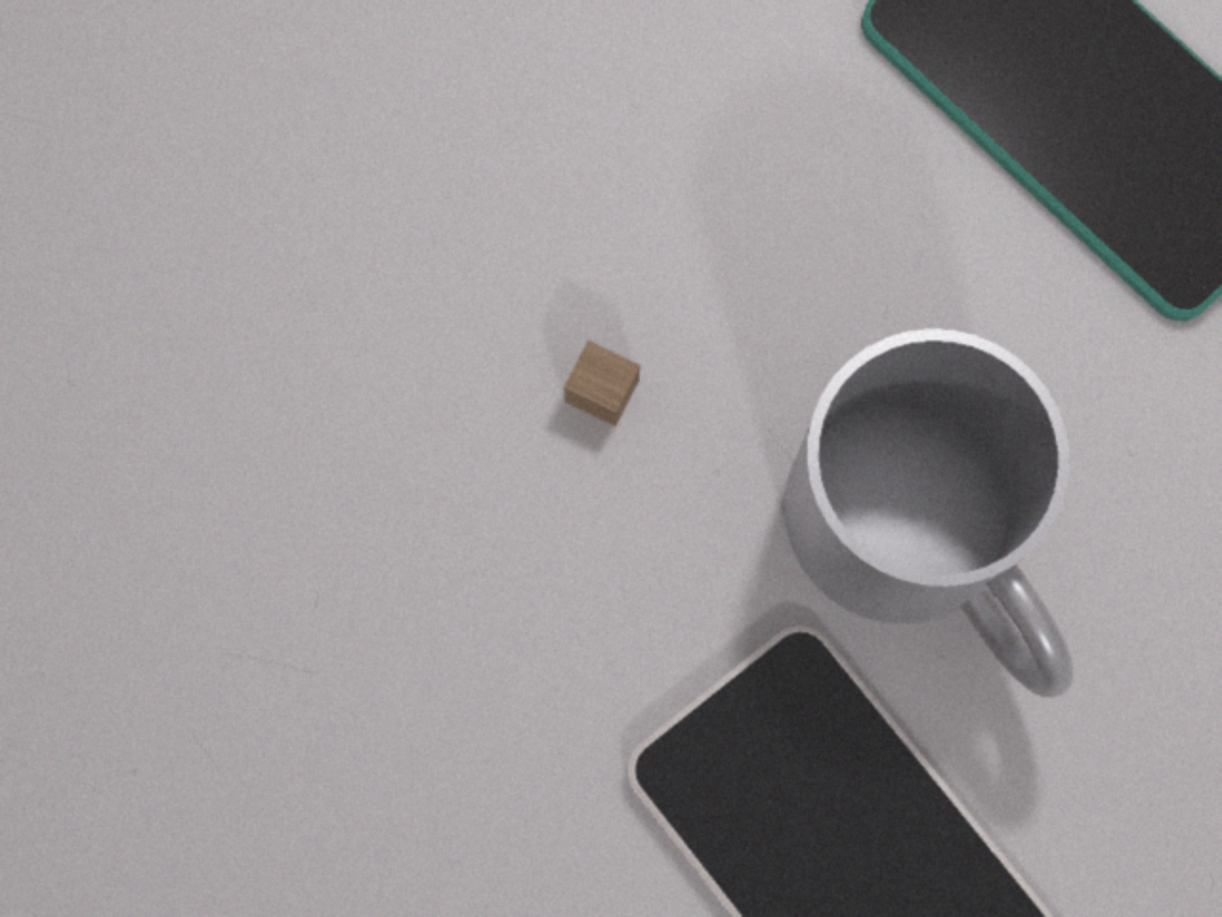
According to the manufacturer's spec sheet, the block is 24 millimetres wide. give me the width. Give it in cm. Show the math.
True size ≈ 2.4 cm (as stated)
So the width is 2.4 cm.
